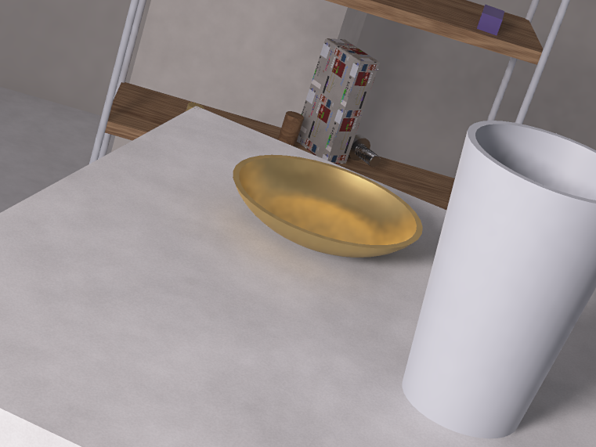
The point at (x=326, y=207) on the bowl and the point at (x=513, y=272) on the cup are 196 mm apart.
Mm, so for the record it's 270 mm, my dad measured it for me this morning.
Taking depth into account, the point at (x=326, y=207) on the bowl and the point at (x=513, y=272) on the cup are 270 mm apart.
